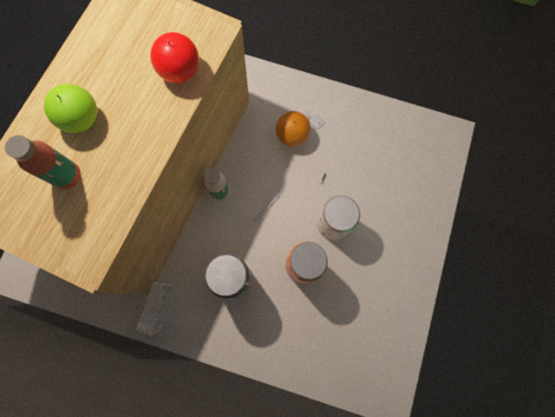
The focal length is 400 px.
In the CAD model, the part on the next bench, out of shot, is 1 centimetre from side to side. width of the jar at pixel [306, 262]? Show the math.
Depth ~ 72.3 cm
Endpoints: (286, 262), (327, 262)
Size in the image = 327 - 286 = 41 px
True size = depth * size in the image / focal length = 72.3 * 41 / 400 = 7.4 cm
